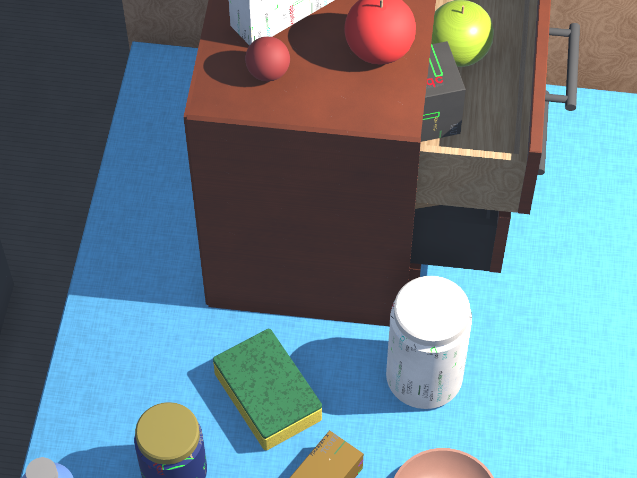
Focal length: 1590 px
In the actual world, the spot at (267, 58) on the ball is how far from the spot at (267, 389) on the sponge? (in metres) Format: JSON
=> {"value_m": 0.39}
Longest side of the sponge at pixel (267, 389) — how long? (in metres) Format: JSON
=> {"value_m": 0.12}
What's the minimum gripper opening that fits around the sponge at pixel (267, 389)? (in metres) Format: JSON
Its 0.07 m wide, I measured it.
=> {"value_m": 0.07}
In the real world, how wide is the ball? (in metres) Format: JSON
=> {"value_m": 0.04}
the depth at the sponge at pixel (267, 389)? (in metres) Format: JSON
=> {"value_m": 1.55}
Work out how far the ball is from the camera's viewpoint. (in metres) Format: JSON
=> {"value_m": 1.37}
